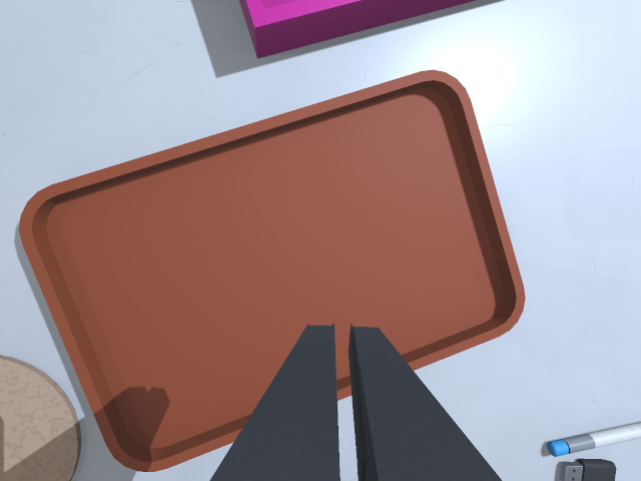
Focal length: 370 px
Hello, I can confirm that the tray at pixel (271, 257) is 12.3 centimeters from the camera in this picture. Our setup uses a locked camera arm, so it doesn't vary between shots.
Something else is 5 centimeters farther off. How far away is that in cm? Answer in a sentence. Going by the figure you gave, it's 17.3 centimeters.
